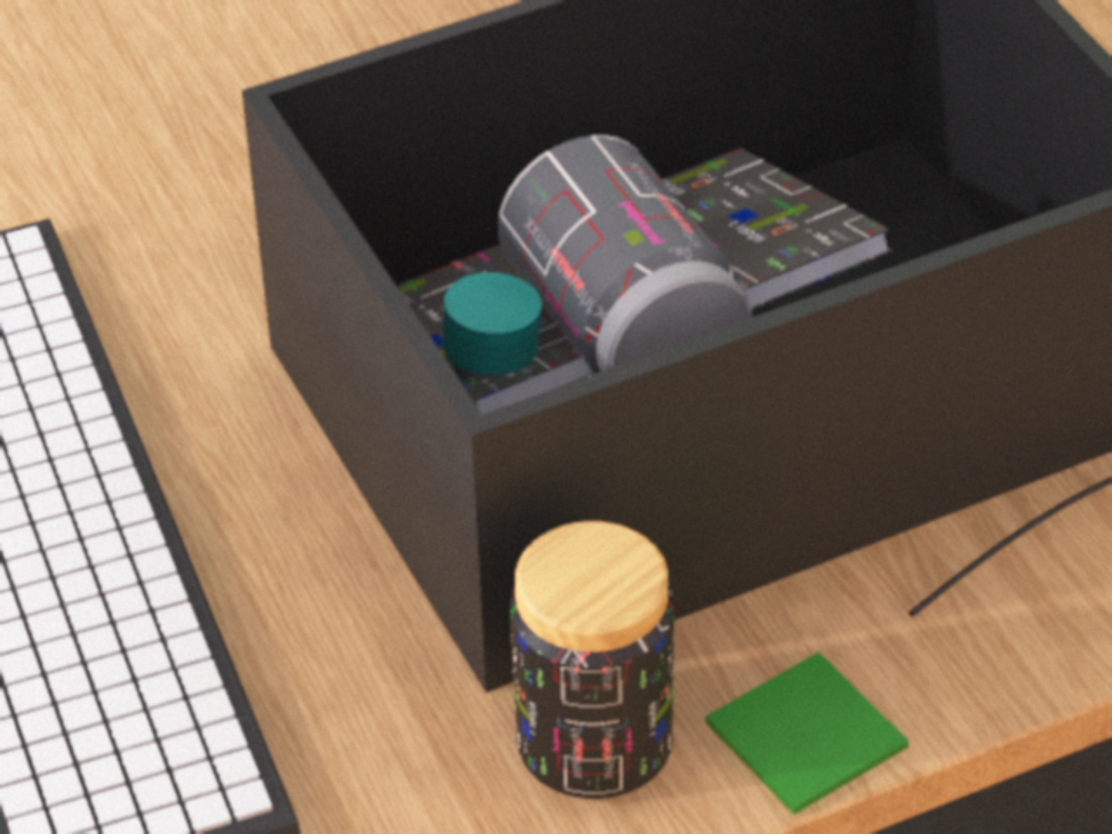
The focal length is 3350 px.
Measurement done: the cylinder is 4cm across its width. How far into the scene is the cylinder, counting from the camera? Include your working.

Real size = 4.0 cm, as given
Endpoints: (443, 324), (539, 324)
Size in pixels = 539 − 443 = 96 px
Depth = focal length × real size ÷ size in pixels = 3350 × 4.0 ÷ 96 = 139.6 cm
